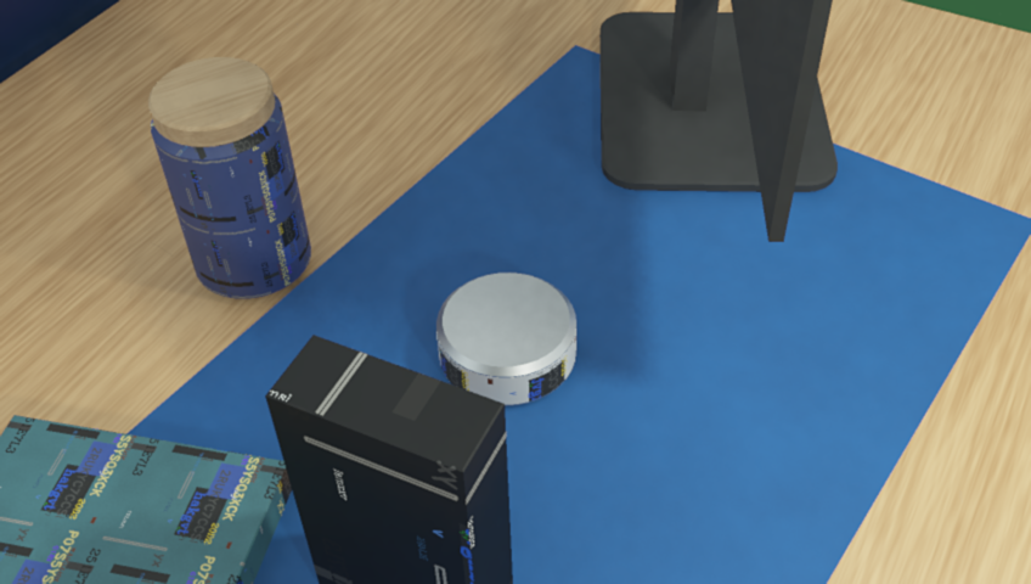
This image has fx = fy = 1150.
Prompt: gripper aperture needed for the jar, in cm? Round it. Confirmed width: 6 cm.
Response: 6 cm

